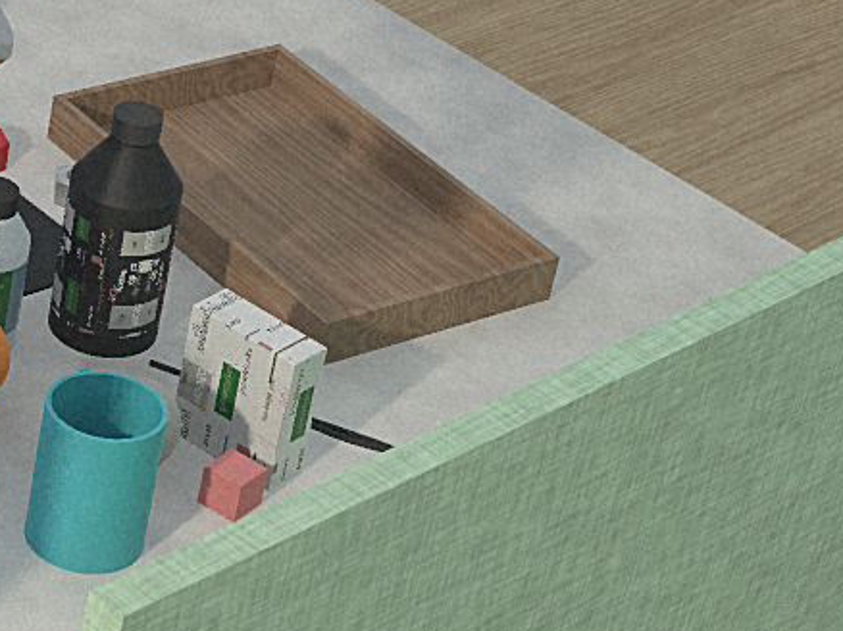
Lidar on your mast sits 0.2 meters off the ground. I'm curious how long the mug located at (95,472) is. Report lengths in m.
0.11 meters
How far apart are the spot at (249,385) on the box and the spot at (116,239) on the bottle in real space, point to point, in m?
0.13 meters
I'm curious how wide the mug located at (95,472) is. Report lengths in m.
0.07 meters
